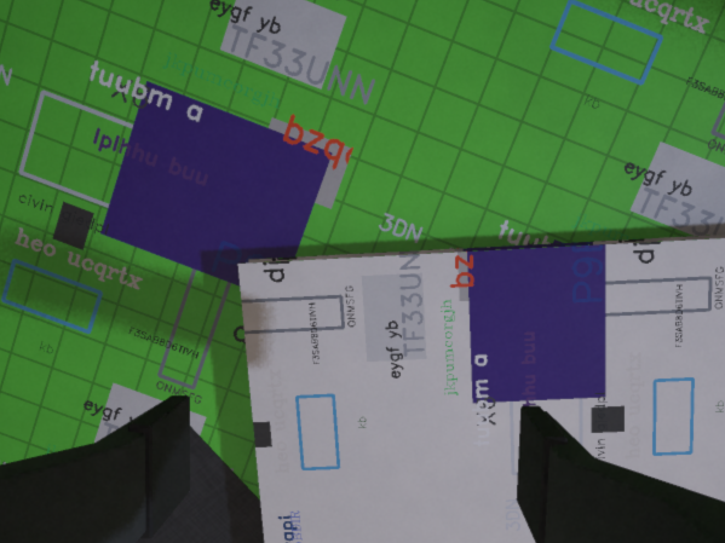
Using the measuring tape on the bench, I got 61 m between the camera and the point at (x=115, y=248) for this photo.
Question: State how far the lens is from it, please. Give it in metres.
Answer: It looks closer to 0.236 m, so I'd double-check that 61 m.

